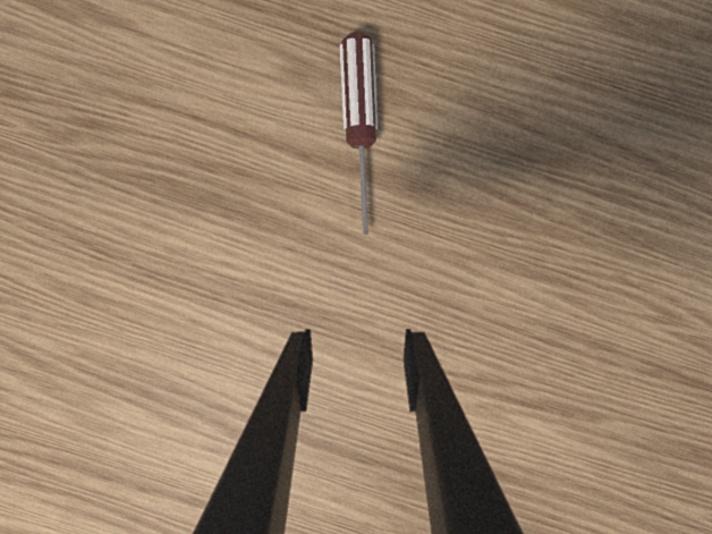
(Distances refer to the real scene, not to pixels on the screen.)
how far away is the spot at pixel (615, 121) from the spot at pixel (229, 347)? approx. 26.3 centimetres
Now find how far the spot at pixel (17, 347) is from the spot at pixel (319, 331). approx. 18.7 centimetres
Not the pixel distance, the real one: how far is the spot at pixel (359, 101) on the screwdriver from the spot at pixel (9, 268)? approx. 23.3 centimetres
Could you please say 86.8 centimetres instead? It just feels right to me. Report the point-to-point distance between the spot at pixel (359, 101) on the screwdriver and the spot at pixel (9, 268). approx. 23.3 centimetres
